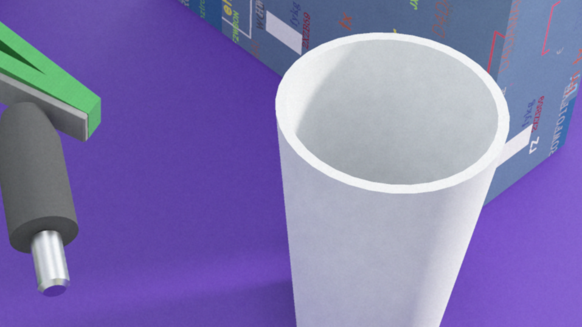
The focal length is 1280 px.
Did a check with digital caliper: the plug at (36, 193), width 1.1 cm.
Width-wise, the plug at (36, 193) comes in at 1.1 cm.
